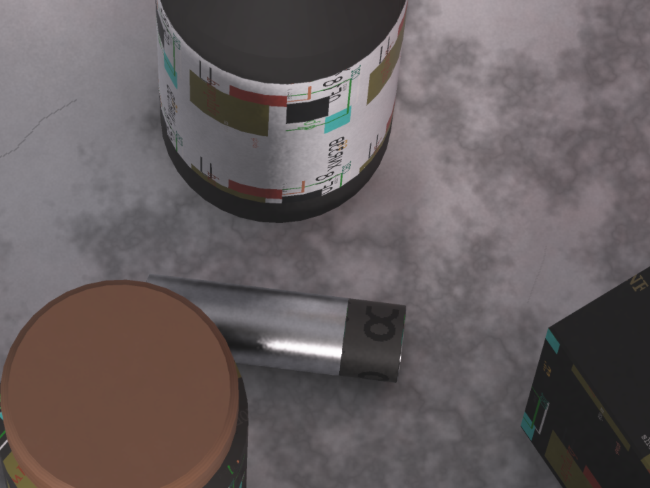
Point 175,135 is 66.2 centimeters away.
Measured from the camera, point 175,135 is 66.2 centimeters away.
